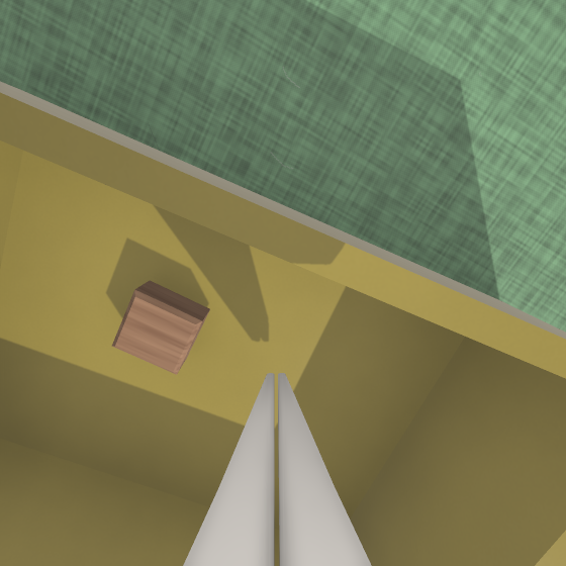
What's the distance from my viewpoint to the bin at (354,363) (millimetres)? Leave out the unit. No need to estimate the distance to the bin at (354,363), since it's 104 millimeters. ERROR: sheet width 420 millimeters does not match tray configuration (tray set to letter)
104
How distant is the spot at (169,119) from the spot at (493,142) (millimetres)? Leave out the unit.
91
